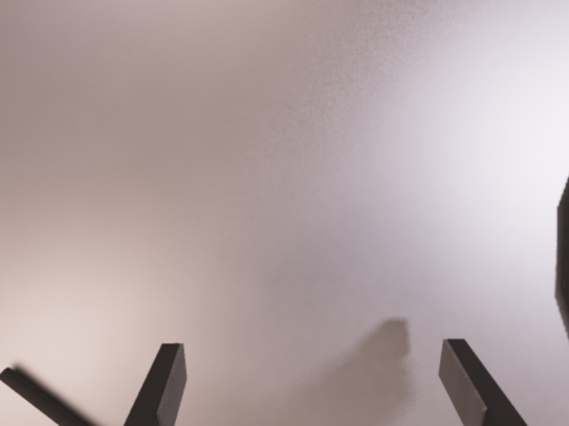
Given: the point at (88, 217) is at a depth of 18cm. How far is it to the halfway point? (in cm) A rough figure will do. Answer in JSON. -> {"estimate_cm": 9}
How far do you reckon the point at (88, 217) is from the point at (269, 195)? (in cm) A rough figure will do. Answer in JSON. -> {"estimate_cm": 7}
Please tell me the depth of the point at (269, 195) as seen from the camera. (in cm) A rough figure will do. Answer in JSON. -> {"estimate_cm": 17}
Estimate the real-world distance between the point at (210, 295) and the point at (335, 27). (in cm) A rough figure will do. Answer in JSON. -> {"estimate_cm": 11}
